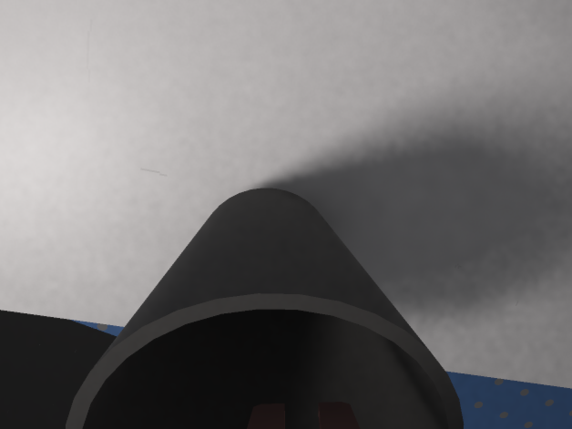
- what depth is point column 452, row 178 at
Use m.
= 0.16
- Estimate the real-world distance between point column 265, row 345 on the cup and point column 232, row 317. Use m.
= 0.018
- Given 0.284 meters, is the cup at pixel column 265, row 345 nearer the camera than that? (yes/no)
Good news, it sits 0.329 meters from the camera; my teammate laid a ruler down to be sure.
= No
